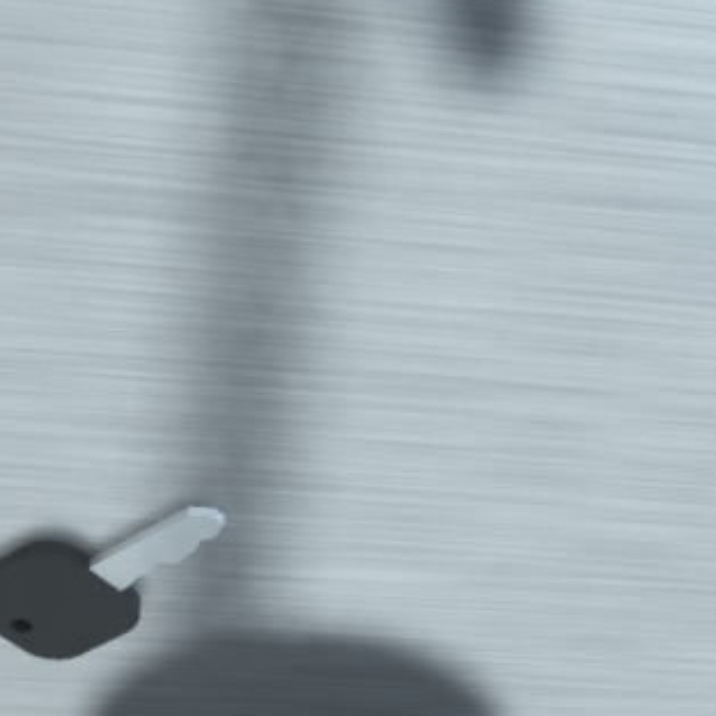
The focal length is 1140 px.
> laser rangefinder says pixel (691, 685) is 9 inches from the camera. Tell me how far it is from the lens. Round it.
You said it's 9 inches.
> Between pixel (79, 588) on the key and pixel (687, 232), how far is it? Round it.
Straight line: 5 inches.
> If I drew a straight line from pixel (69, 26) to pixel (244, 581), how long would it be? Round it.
It comes to 4 inches.
